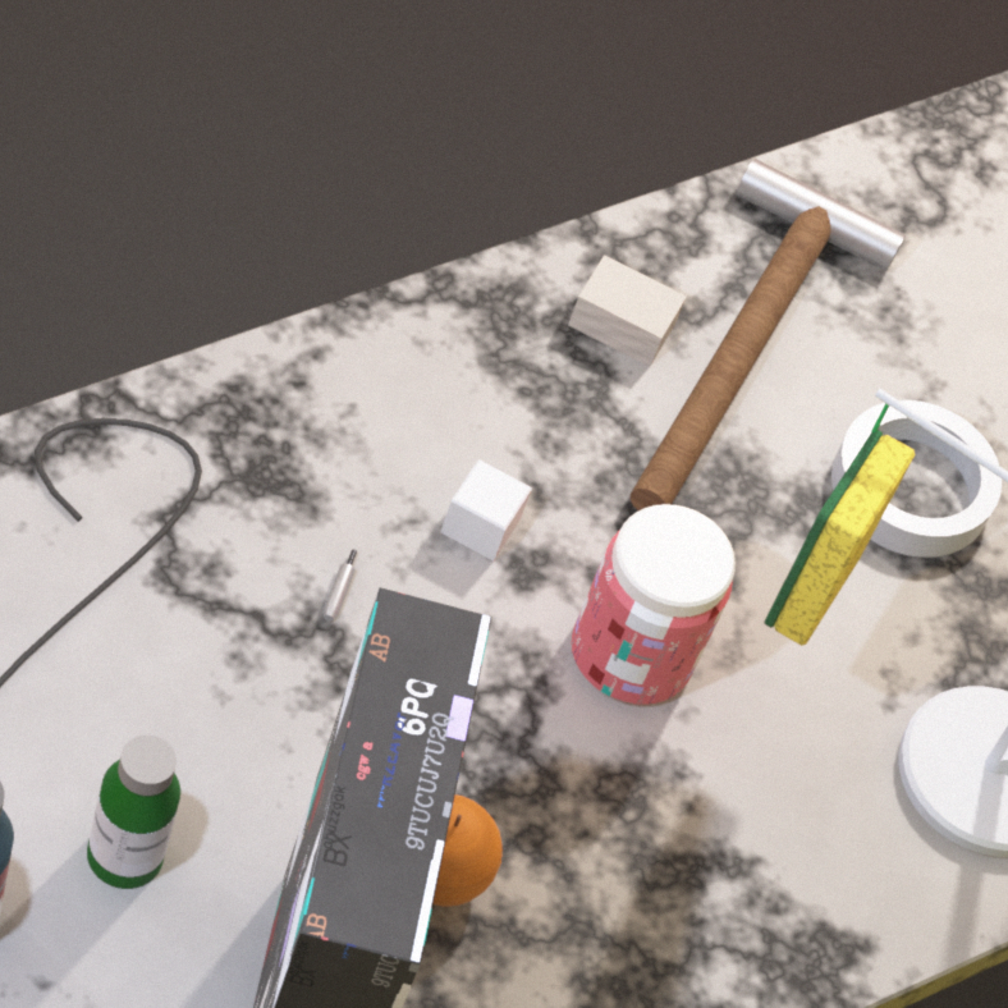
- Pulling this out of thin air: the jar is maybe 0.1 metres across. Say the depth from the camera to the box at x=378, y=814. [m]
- About 1.66 metres.
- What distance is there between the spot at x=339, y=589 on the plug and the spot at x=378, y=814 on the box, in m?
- About 0.44 metres.
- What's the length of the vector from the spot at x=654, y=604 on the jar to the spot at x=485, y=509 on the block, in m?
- About 0.15 metres.
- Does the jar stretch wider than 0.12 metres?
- No.
